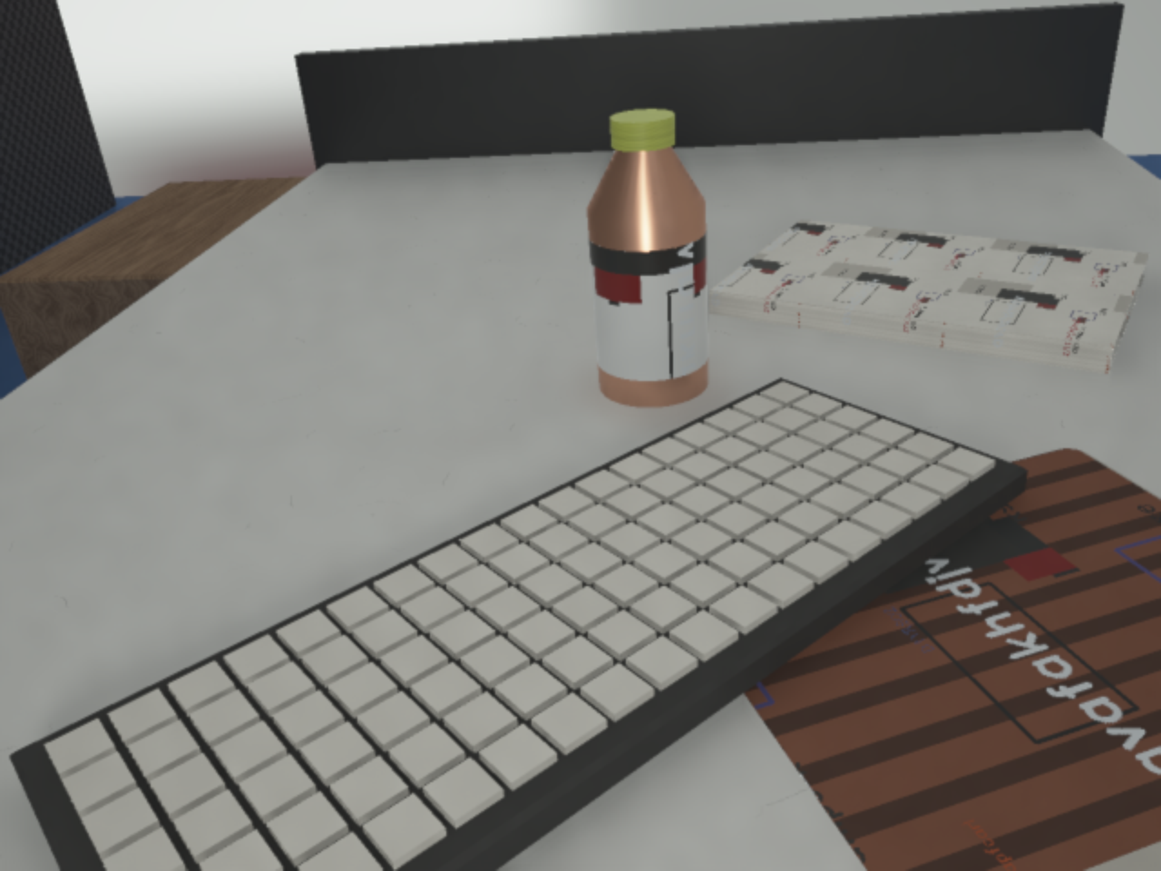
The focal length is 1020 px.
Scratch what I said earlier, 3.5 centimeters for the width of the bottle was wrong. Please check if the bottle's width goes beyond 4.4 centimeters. yes
